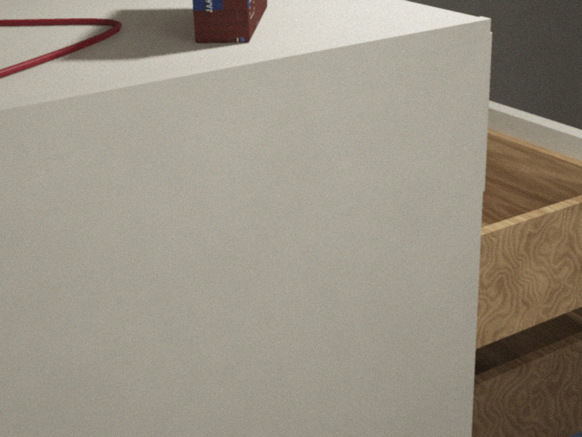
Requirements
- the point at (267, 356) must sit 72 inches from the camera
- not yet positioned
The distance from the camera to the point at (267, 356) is 18.9 inches.
